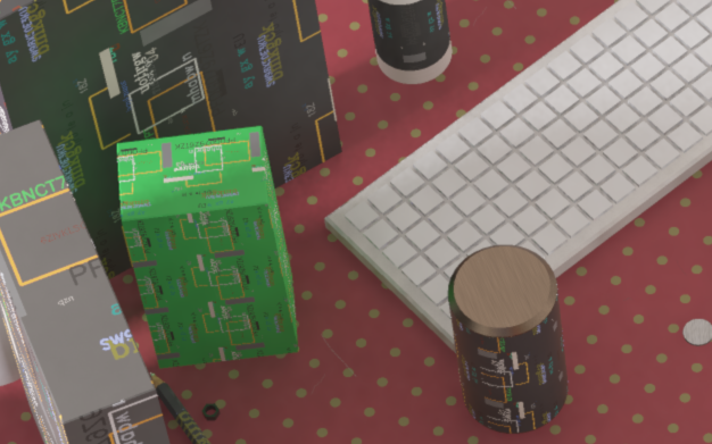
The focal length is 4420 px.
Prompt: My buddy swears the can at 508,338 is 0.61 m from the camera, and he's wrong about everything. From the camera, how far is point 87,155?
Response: The depth is 2.72 m.

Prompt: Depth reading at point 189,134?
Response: Estimated at 2.76 m.

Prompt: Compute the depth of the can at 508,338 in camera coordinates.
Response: It's roughly 2.64 m from the lens.

